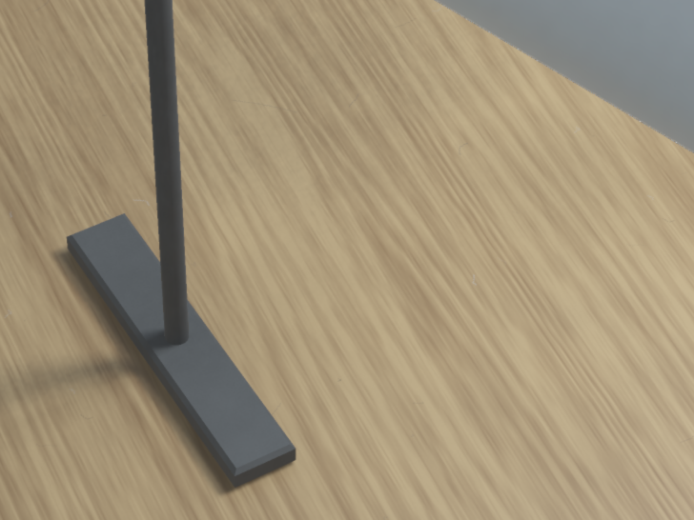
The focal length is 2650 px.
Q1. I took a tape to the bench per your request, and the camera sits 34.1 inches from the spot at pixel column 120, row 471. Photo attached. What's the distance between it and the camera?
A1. 34.1 inches

